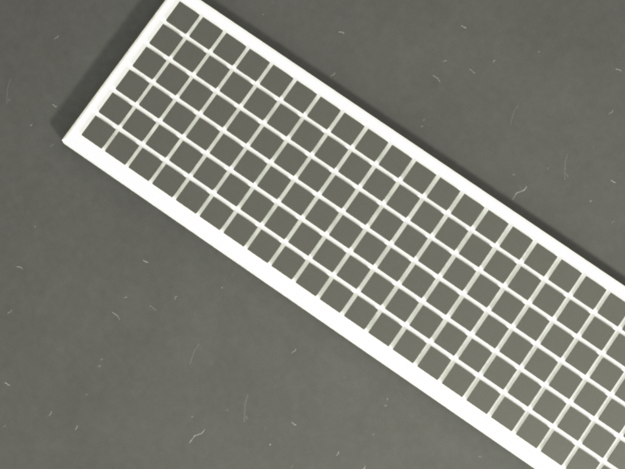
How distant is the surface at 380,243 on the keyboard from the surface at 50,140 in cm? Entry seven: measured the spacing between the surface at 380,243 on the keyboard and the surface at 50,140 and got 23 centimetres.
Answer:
23 centimetres
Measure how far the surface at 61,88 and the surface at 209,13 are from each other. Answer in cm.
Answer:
11.1 centimetres
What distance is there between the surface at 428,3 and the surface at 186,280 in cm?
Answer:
24.7 centimetres
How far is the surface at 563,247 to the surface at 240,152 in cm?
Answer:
21.9 centimetres
